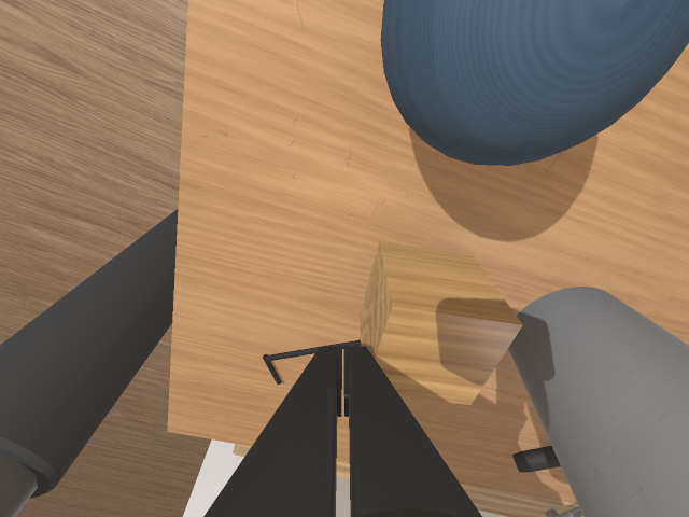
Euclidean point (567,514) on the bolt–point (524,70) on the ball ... 339 millimeters
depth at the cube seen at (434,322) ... 90 millimeters
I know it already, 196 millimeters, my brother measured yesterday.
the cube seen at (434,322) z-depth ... 196 millimeters
